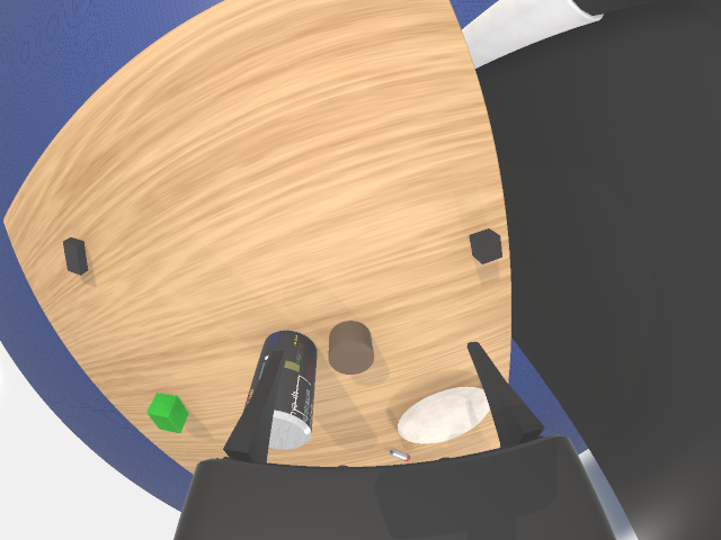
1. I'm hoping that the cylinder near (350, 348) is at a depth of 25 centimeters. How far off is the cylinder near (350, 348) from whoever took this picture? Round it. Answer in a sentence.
The depth of the cylinder near (350, 348) is 28 centimeters.
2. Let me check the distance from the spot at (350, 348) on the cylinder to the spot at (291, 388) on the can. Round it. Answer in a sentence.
Measured point to point, the spot at (350, 348) on the cylinder and the spot at (291, 388) on the can are 8 centimeters apart.
